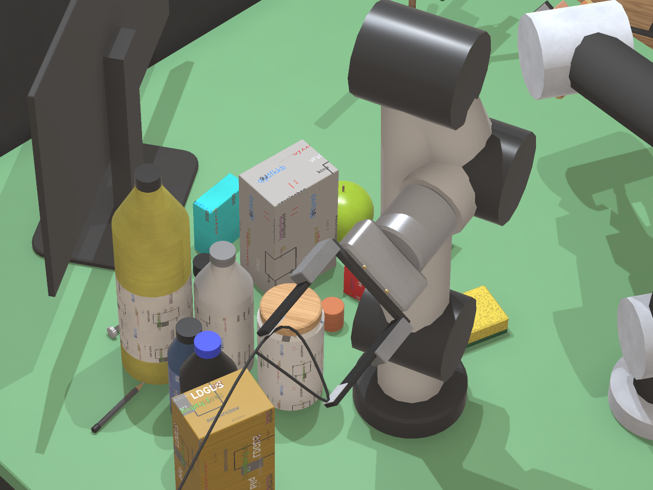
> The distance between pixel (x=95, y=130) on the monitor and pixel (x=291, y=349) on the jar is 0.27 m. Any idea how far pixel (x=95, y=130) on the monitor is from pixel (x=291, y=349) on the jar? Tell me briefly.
Straight line: 0.27 m.
